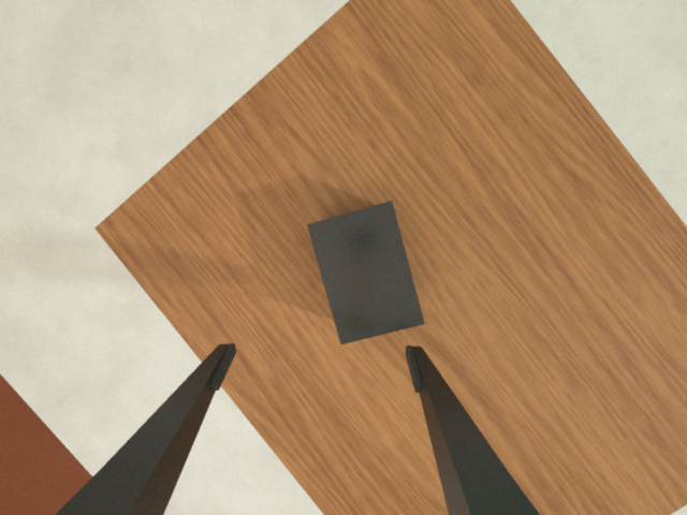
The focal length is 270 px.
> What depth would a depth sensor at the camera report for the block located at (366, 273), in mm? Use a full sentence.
The camera is separated from the block located at (366, 273) by 153 mm.
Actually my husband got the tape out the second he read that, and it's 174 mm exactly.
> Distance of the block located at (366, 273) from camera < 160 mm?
nope
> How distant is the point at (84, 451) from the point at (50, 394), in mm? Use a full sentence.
In the real scene, the point at (50, 394) and the point at (84, 451) are separated by 59 mm, point to point.
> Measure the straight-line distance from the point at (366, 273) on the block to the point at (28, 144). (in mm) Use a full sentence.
As the crow flies, the point at (366, 273) on the block to the point at (28, 144) is 304 mm.
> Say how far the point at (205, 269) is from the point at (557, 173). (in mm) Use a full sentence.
Measured point to point, the point at (205, 269) and the point at (557, 173) are 284 mm apart.
